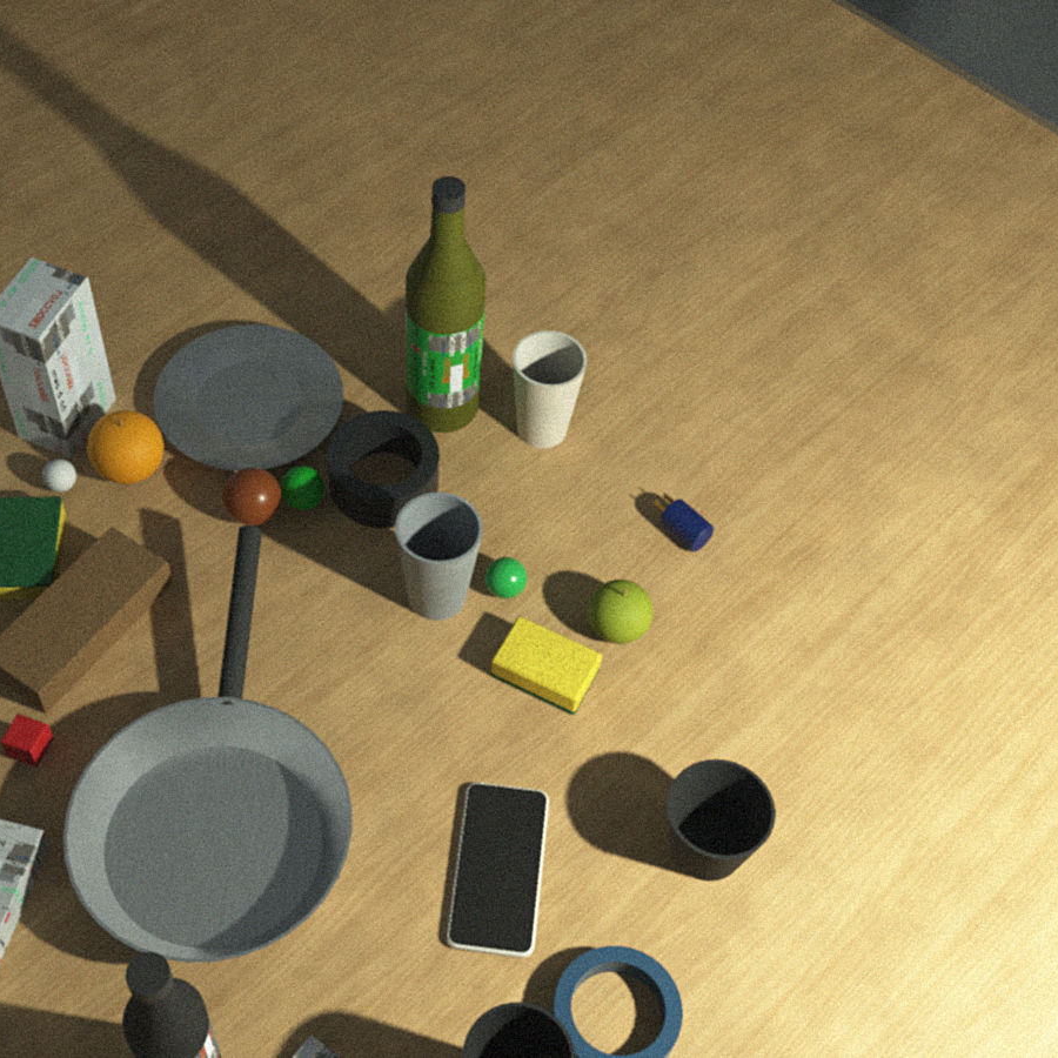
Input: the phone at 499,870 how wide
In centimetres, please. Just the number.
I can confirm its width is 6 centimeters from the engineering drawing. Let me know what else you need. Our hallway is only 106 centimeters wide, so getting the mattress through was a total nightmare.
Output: 6
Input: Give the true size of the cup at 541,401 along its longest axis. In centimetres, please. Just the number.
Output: 10
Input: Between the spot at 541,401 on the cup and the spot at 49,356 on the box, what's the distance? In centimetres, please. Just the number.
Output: 38
